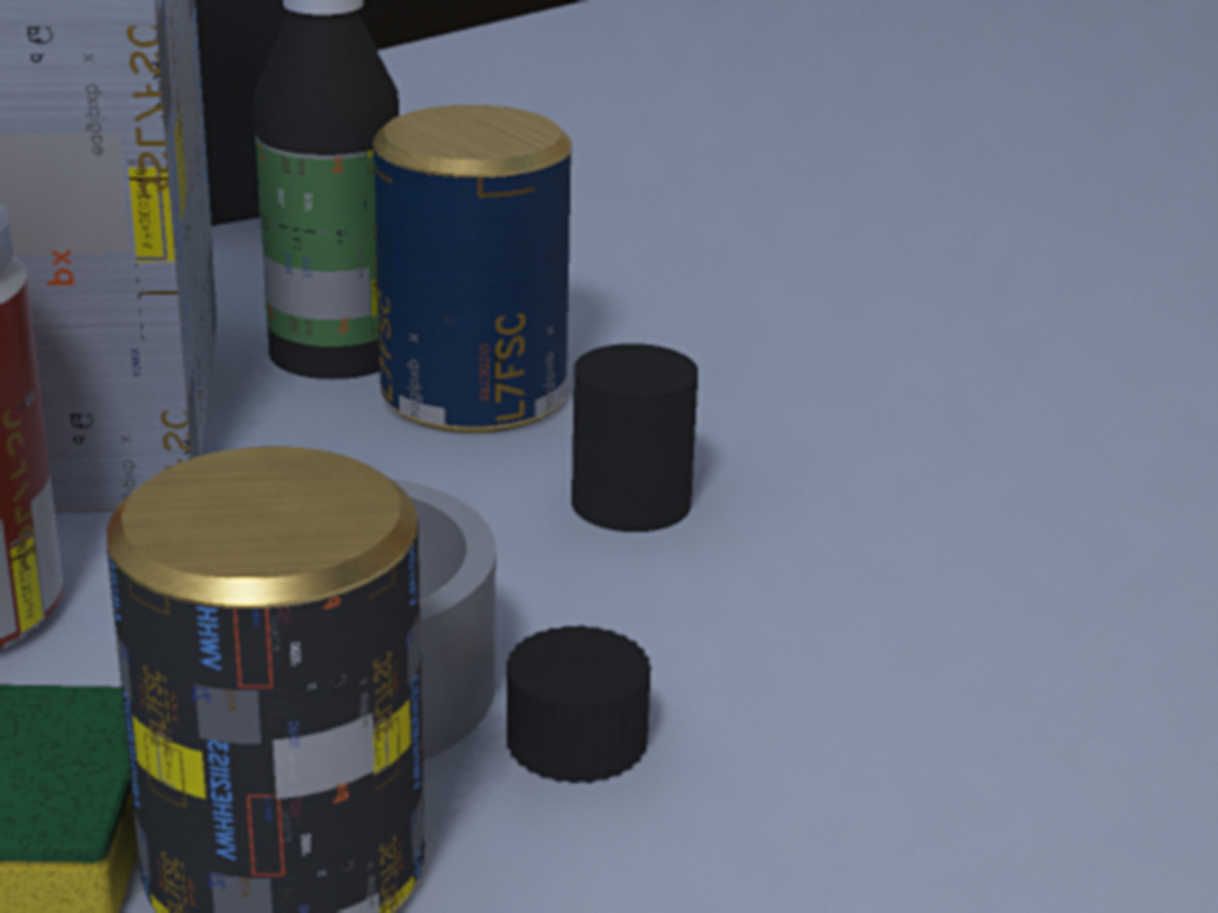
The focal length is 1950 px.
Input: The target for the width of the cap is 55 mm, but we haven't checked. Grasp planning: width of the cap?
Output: My estimate is 40 mm.
